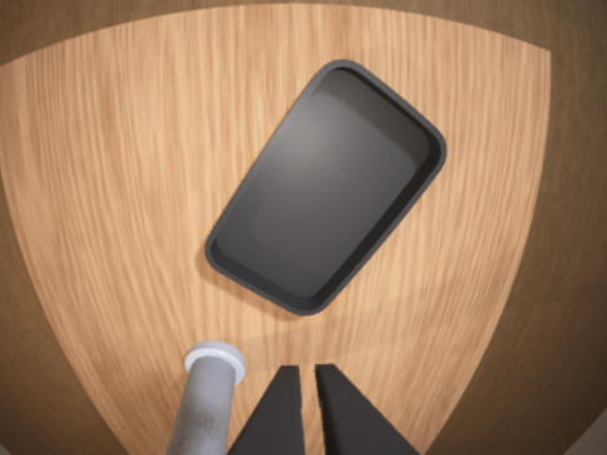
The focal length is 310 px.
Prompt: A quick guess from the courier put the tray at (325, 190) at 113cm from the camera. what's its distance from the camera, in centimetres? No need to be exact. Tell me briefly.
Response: 33cm or so.

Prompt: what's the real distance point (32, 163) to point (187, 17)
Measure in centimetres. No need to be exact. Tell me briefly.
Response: Roughly 28cm.

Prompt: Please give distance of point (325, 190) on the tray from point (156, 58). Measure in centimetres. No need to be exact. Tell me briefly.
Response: Looks like 23cm.

